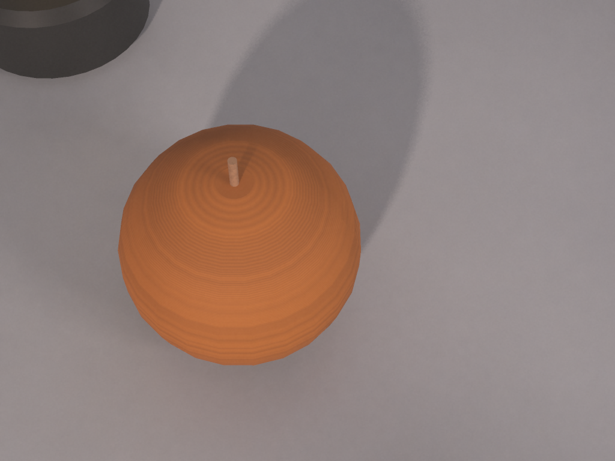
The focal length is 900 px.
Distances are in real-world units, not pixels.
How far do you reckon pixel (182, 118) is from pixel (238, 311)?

about 0.119 metres

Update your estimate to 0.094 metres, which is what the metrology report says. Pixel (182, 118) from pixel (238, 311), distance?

0.094 metres

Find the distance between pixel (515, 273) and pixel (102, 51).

about 0.135 metres

